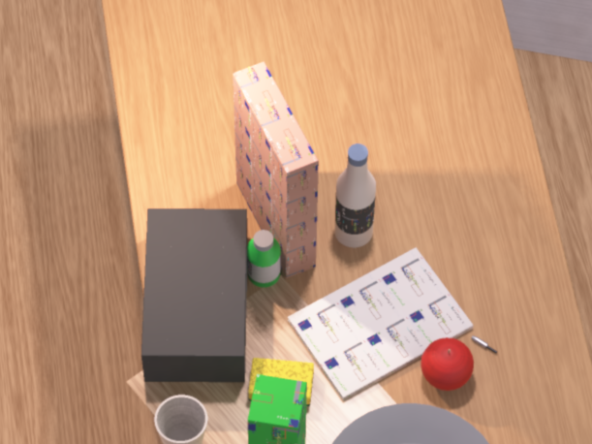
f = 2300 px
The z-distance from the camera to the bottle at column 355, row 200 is 3.46 metres.
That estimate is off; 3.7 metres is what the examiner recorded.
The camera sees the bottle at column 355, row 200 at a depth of 3.7 metres.
